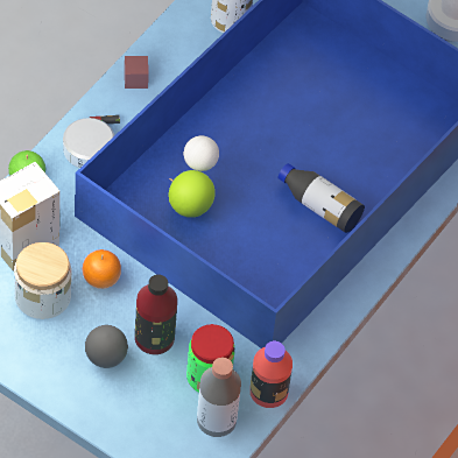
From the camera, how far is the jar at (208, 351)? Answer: 3.8 m
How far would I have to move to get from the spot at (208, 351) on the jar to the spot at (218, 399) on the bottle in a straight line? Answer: 0.09 m
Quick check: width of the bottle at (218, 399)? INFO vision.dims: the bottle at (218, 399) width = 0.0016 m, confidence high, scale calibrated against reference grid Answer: Roughly 0.06 m. The 0.0016 m figure must have the wrong number or unit.
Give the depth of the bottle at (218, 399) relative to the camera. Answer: 3.75 m
